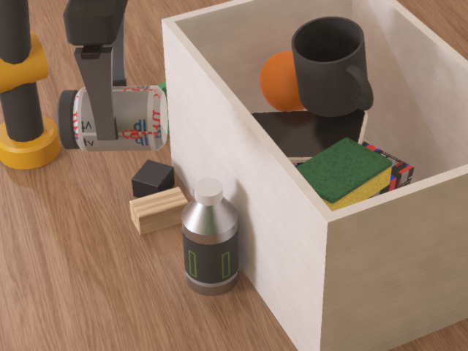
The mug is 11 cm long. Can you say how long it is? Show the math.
True span ≈ 11.0 cm (your figure)
Answer: 11.0 cm
